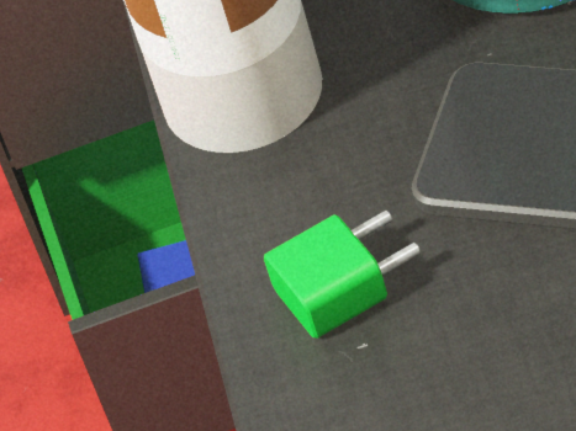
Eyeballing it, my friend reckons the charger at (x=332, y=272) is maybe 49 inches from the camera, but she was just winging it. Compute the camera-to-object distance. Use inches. Maybe 37.2 inches.
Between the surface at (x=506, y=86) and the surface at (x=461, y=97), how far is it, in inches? ~0.6 inches
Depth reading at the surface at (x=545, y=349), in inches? It's 36.7 inches away.
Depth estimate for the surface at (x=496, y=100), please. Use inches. Depth: 39.4 inches.
